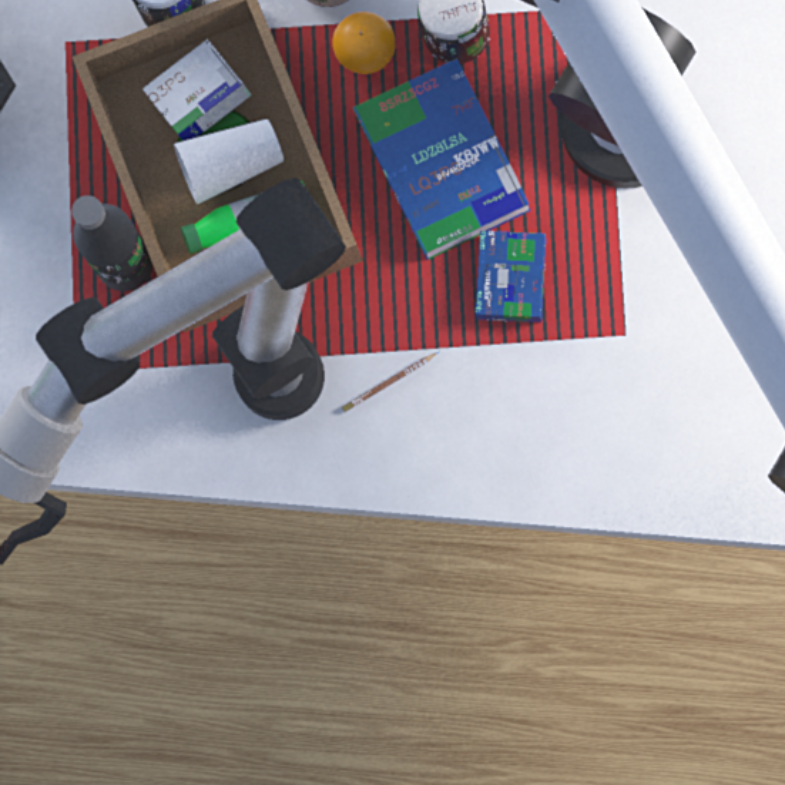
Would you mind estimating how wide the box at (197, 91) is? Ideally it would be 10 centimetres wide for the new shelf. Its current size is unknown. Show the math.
Distance ≈ 364.2 cm
Opposite edges: (165, 116), (228, 67)
Apparent span = √((228 - 165)² + (116 - 67)²) = 80 px
Focal length ≈ 3500 px
Physical span = distance × apparent span / focal length = 364.2 × 80 / 3500 = 8.3 cm
